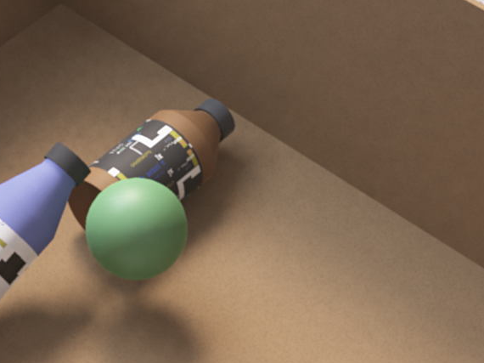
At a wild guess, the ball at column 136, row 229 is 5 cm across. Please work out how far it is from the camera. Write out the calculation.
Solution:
True size ≈ 6.6 cm
Edges: (91, 251), (182, 206)
Size in pixels = √((182 − 91)² + (251 − 206)²) = 102 px
Focal length ≈ 1750 px
Depth = focal length × true size / size in pixels = 1750 × 6.6 / 102 = 113.2 cm
